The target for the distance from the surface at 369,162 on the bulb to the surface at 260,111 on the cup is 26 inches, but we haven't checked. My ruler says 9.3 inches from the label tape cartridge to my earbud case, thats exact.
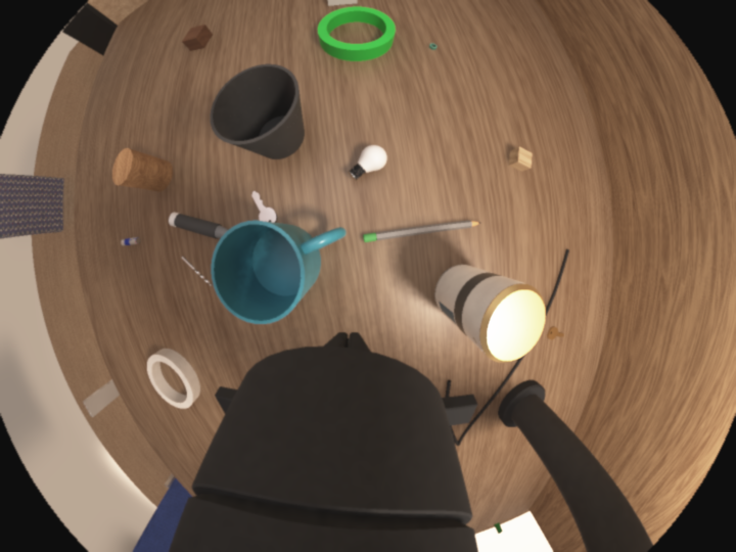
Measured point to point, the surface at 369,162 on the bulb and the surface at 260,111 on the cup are 5.4 inches apart.
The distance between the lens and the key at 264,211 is 9.8 inches.
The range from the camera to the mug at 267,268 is 10.2 inches.
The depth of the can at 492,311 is 6.2 inches.
